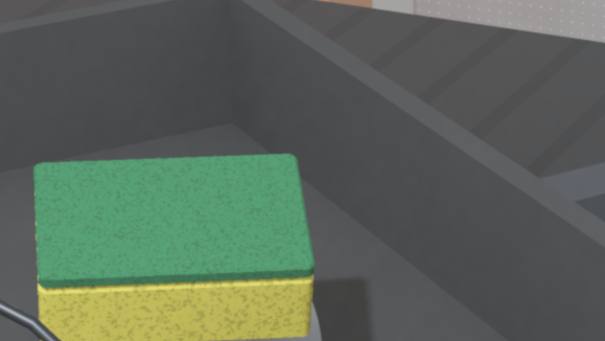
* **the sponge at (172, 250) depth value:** 89.5 cm
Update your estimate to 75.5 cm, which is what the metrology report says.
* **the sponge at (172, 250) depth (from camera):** 75.5 cm
